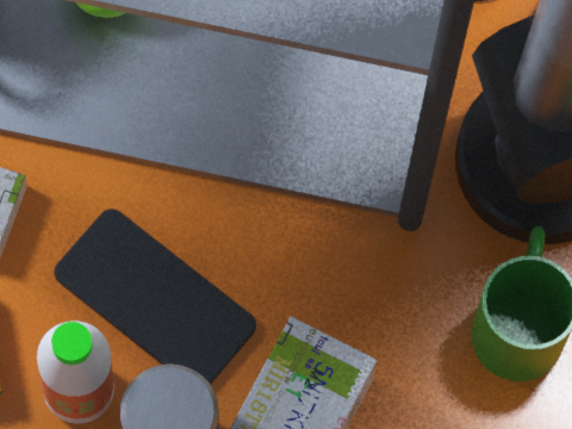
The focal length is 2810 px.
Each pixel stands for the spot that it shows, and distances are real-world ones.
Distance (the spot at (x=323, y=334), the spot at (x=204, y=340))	0.11 m
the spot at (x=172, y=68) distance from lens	2.29 m
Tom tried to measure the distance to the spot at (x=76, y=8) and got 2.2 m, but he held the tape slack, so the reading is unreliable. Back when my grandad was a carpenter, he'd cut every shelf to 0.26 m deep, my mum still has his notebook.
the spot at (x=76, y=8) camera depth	2.3 m
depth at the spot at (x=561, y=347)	2.18 m
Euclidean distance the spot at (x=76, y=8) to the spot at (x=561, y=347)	0.49 m
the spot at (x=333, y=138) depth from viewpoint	2.27 m
